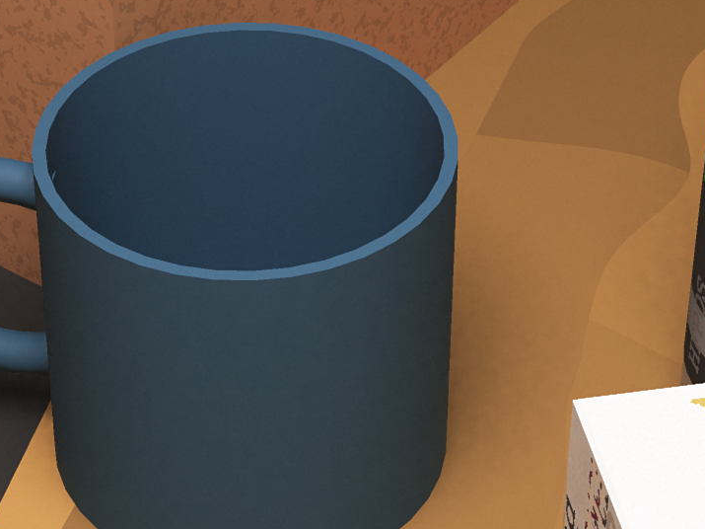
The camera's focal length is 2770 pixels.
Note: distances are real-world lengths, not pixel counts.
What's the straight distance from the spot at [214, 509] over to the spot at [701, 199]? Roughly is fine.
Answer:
Around 13 cm.
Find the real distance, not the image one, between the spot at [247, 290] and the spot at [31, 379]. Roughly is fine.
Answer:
Around 12 cm.
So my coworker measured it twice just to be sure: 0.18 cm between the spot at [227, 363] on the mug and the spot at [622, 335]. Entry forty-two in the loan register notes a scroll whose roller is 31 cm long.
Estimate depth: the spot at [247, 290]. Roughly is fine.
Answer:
Around 56 cm.
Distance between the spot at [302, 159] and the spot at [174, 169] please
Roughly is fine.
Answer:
Around 3 cm.
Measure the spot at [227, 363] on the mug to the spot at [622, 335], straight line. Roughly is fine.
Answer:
About 14 cm, going by the photo. Is 0.18 cm a typo?
